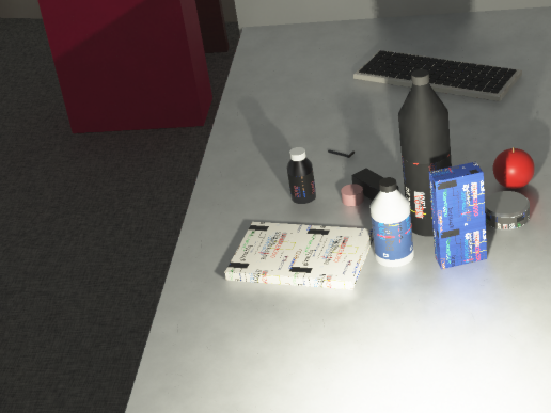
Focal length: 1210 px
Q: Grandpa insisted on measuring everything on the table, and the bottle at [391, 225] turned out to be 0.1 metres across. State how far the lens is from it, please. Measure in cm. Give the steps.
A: Real size = 10.0 cm (from the question)
Edge pixels: (371, 223), (411, 220)
Size in the image = √((411 - 371)² + (223 - 220)²) = 40 px
Depth = focal length · real size / size in the image = 1210 · 10.0 / 40 = 302.5 cm
